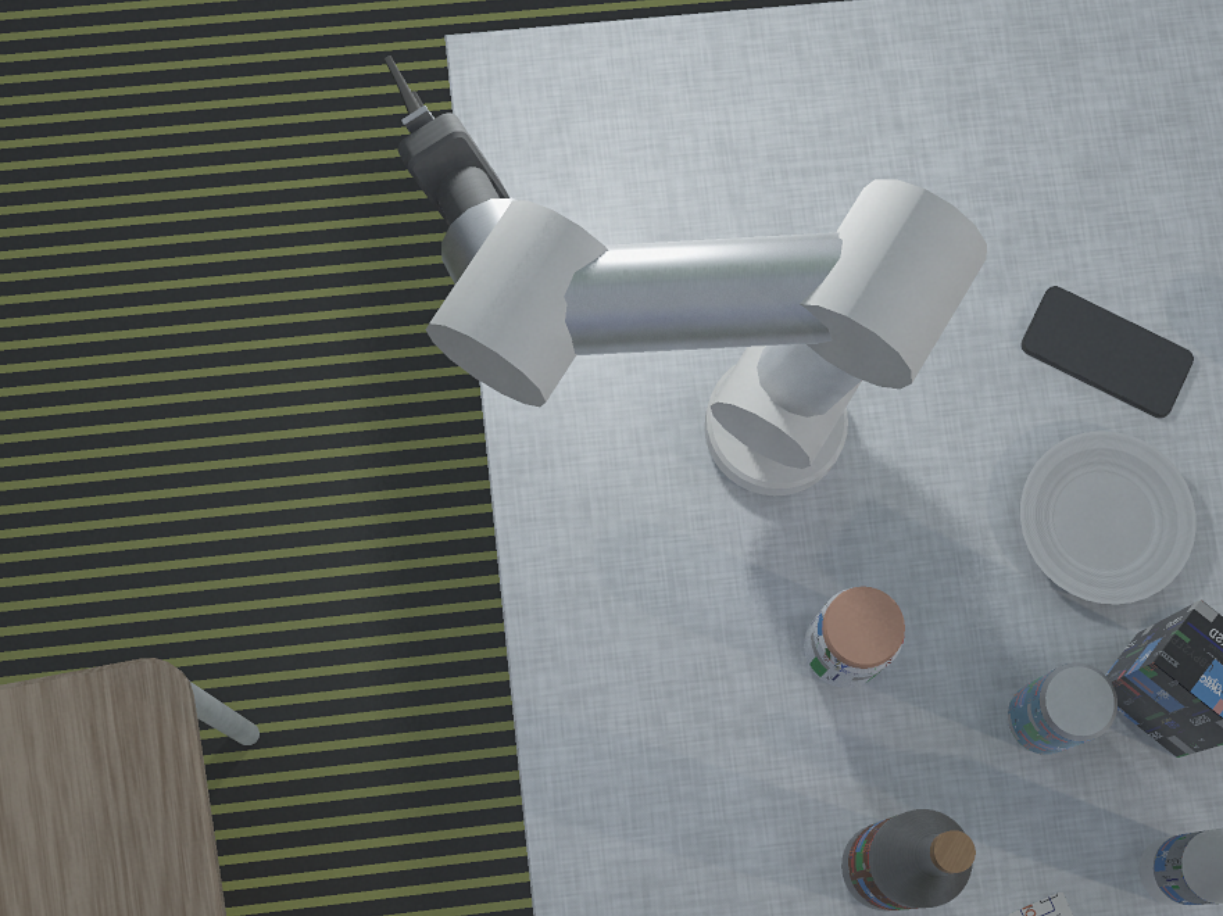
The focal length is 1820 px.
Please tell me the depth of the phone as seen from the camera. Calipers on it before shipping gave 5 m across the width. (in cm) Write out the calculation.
5 m can't be right, so I'll go by the picture.
Physical size ≈ 7.3 cm
Edge pixels: (1091, 384), (1124, 318)
Size in pixels = sqrt((1124 - 1091)^2 + (384 - 318)^2) = 74 px
Depth = focal length * physical size / size in pixels = 1820 * 7.3 / 74 = 179.5 cm
